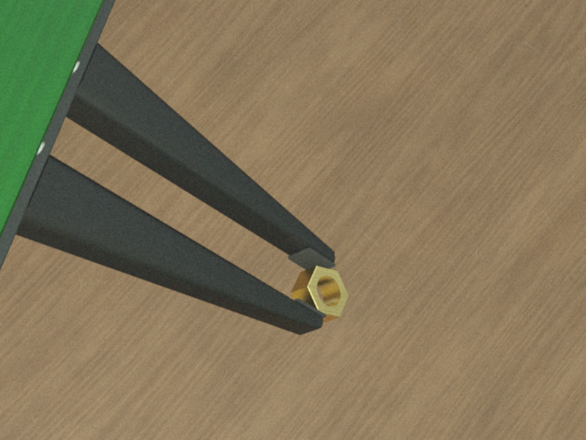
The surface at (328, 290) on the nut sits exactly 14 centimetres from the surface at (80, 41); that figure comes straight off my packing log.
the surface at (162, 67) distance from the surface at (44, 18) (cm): 31
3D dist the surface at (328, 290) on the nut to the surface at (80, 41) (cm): 14
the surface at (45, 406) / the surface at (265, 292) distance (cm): 25
